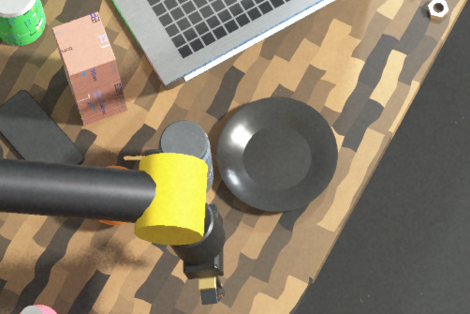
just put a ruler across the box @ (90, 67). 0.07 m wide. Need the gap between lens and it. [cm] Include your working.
Actual size ≈ 7.0 cm, as given
Edges: (66, 76), (115, 60)
Size in pixels = sqrt((115 - 66)^2 + (76 - 60)^2) = 52 px
Focal length ≈ 1860 px
Depth = focal length * actual size / size in pixels = 1860 * 7.0 / 52 = 250.4 cm
